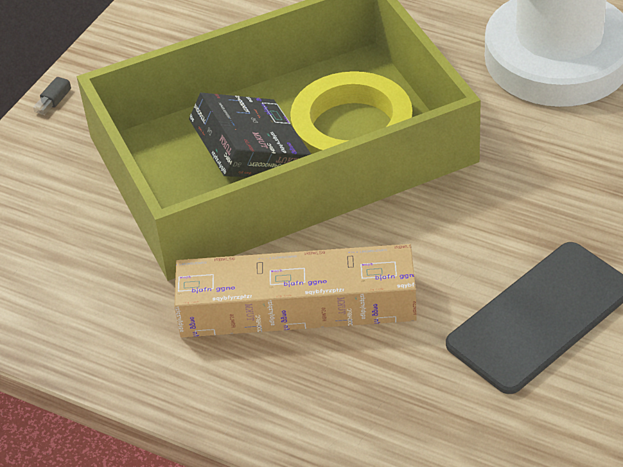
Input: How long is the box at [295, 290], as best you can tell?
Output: approx. 0.19 m
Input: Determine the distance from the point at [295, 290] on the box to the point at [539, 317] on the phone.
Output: approx. 0.2 m
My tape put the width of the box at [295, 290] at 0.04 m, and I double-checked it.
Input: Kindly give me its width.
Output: 0.04 m
